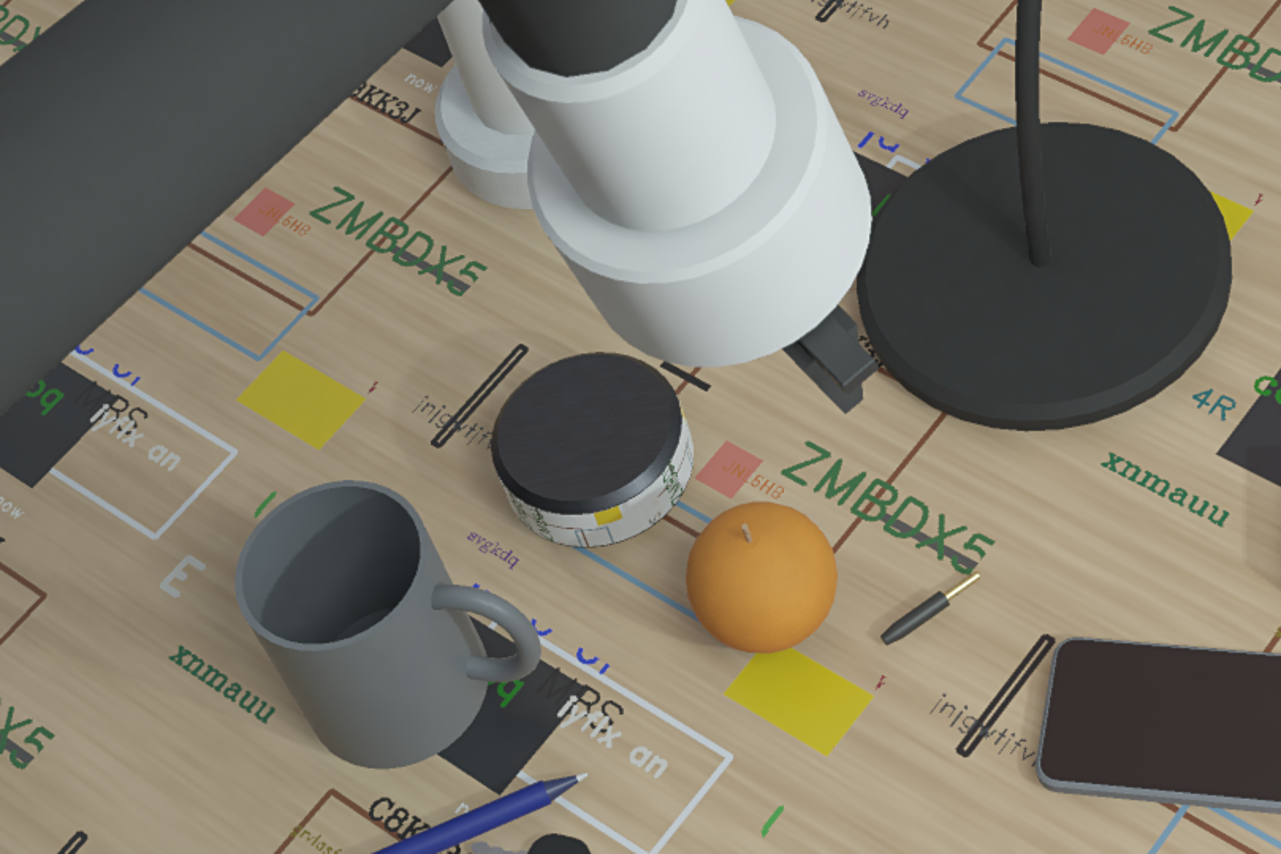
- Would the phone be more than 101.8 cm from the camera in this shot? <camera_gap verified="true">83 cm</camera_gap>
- No.
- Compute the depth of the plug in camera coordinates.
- 87.2 cm.
